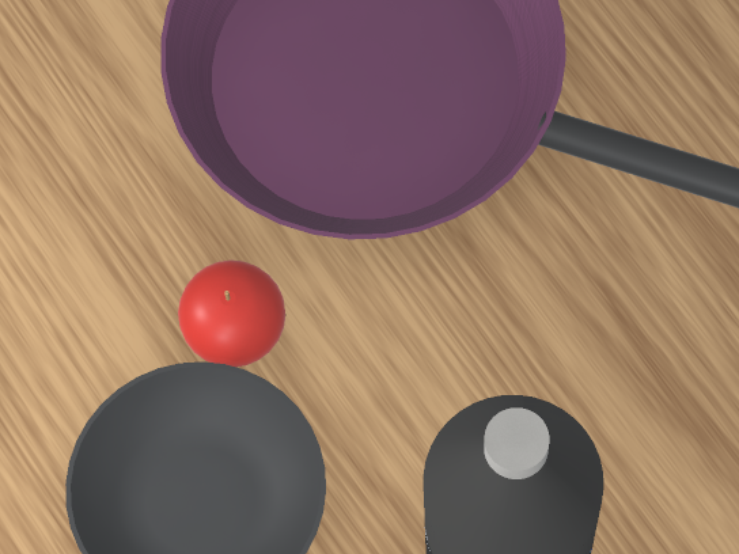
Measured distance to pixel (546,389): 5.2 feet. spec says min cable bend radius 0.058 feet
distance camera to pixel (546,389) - 5.2 feet.
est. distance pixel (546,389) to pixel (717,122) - 0.6 feet.
